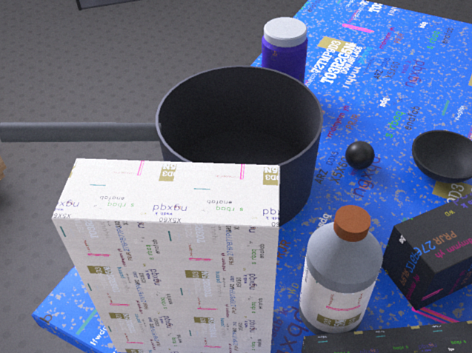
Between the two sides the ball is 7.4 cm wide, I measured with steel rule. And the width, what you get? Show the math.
True size ≈ 7.4 cm (your figure)
No estimate is needed, so the answer is 7.4 cm.
